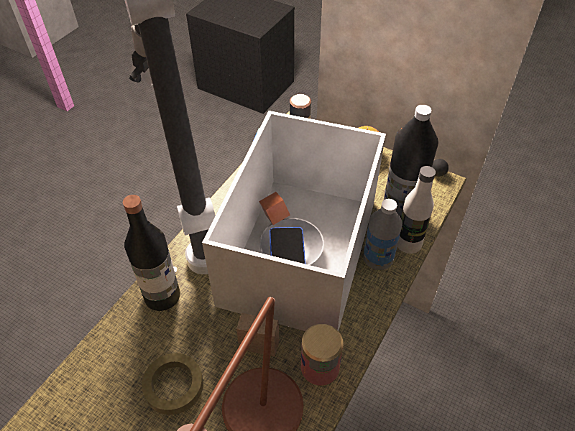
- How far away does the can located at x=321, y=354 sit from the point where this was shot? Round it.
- about 99 cm
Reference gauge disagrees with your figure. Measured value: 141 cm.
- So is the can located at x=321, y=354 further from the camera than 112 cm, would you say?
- yes
